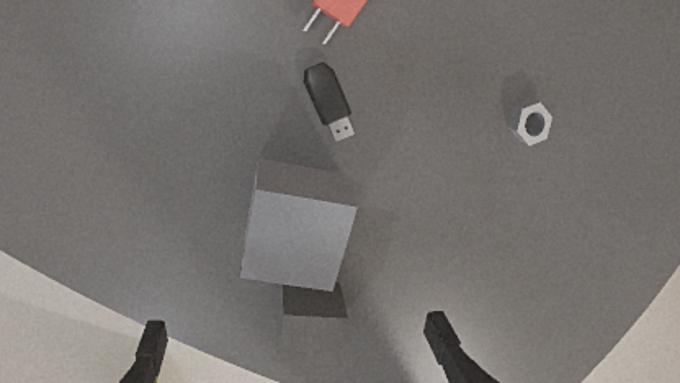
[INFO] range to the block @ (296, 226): 21.8 cm.
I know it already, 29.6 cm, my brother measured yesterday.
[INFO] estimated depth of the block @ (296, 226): 29.6 cm.
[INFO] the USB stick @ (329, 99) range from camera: 32.6 cm.
